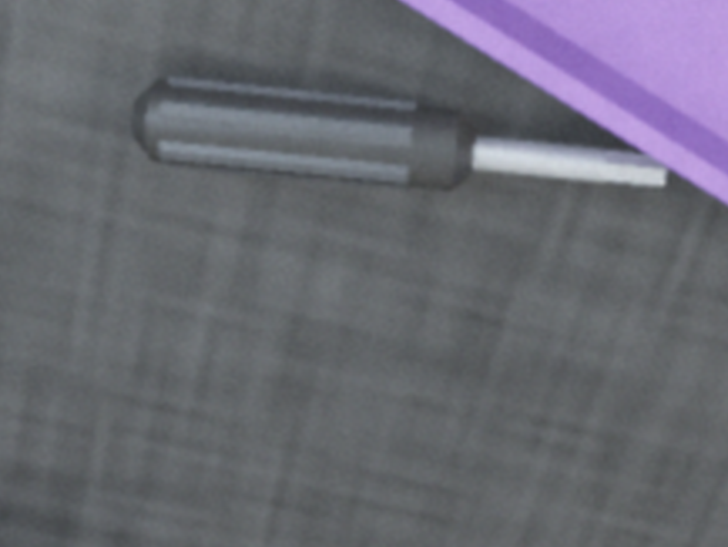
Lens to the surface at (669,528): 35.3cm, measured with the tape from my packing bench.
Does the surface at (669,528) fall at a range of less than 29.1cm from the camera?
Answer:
nope
